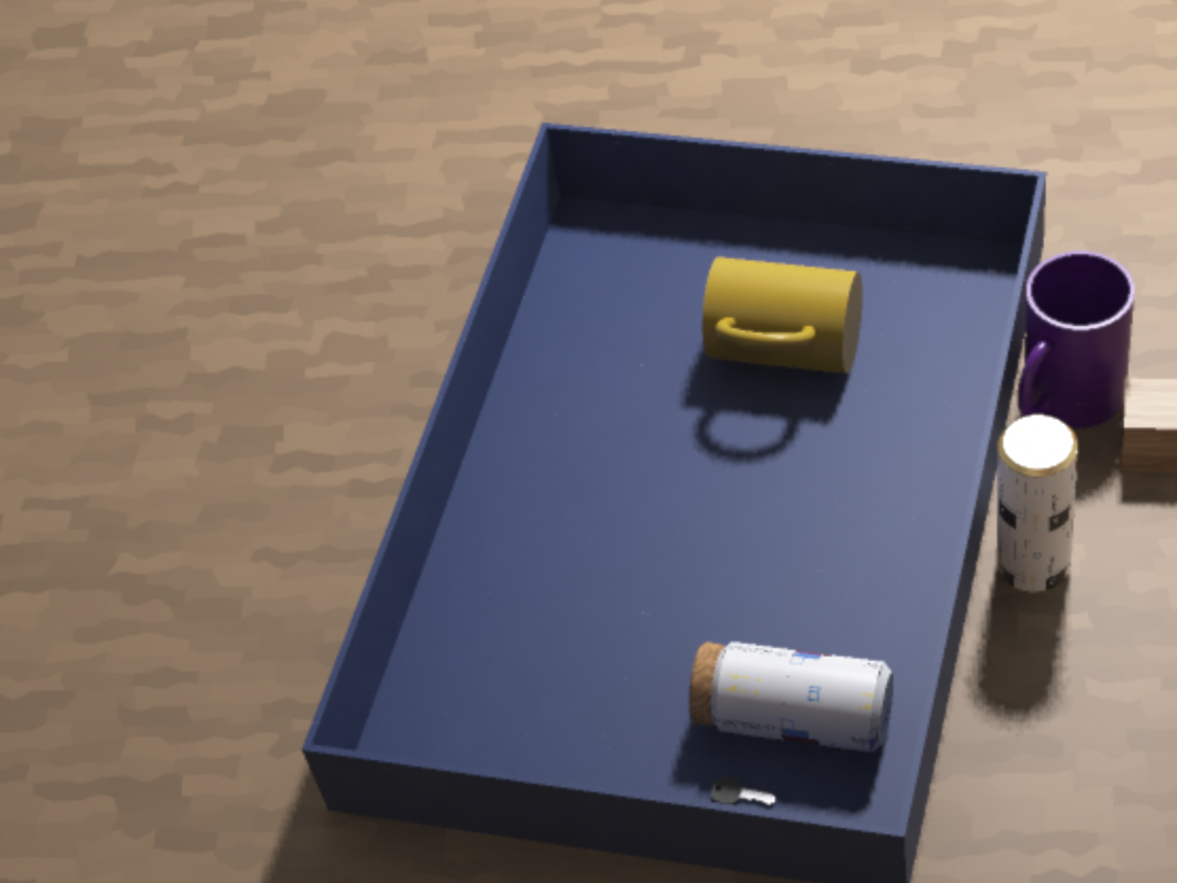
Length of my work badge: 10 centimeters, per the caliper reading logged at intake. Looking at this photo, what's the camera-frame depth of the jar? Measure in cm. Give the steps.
Real span: about 13.5 cm
Opposite edges: (690, 682), (889, 708)
Apparent span = sqrt((889 - 690)^2 + (708 - 682)^2) = 201 px
Focal length: about 2310 px
Distance from the camera = focal length * real span / apparent span = 2310 * 13.5 / 201 = 155.1 cm
